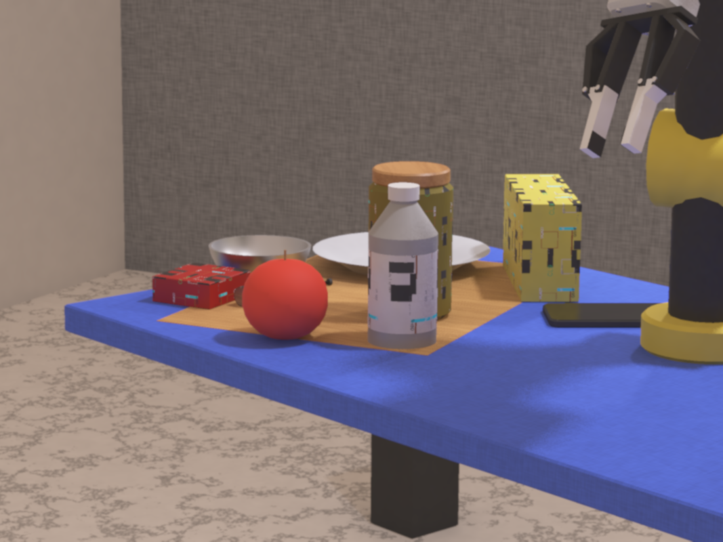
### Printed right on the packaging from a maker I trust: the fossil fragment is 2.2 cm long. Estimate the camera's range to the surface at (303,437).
About 494 cm

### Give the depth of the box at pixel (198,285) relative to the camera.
About 219 cm

